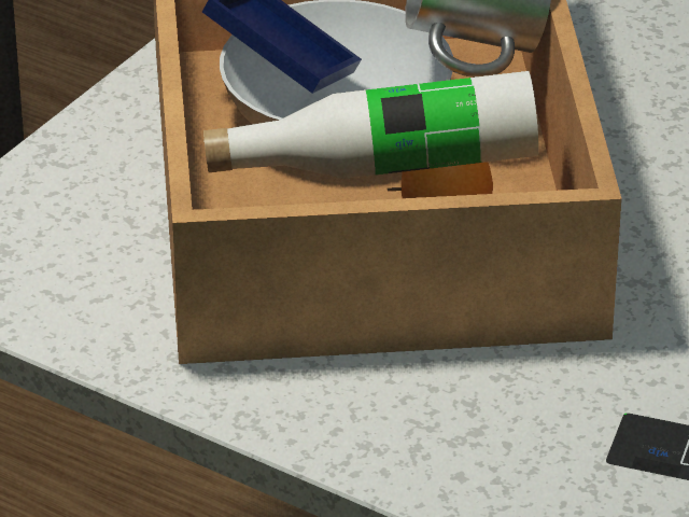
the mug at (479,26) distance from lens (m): 2.2
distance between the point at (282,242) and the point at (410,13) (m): 0.3
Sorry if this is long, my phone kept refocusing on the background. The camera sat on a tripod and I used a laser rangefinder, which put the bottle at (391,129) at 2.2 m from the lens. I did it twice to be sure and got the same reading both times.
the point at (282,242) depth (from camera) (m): 2.1
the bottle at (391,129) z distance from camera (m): 2.2
